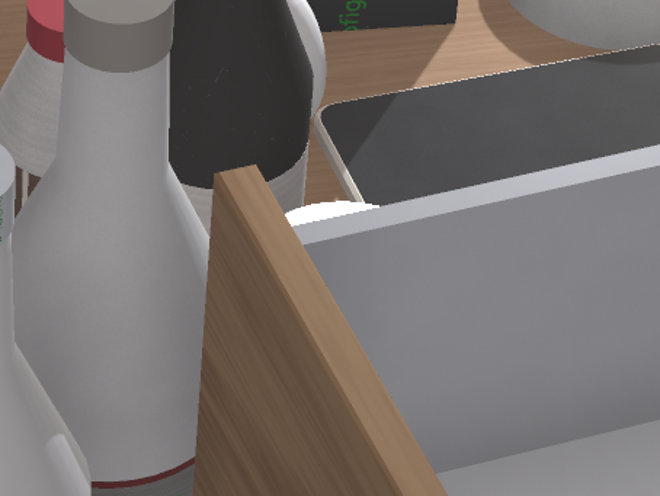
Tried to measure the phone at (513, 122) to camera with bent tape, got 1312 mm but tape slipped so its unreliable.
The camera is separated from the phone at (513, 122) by 1609 mm.
